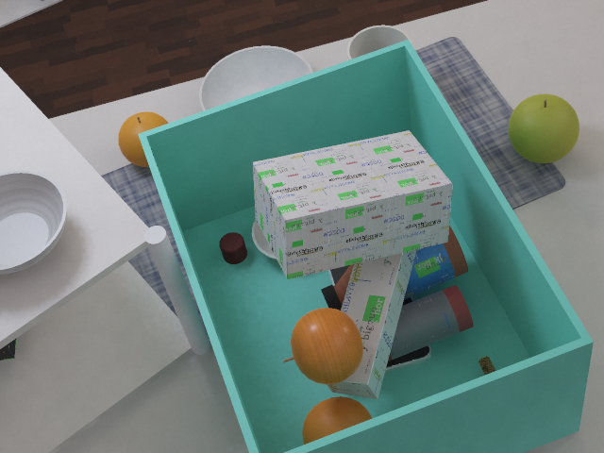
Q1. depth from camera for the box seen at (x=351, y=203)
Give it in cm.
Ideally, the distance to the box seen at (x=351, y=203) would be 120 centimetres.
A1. I'd estimate 97.5 centimetres.

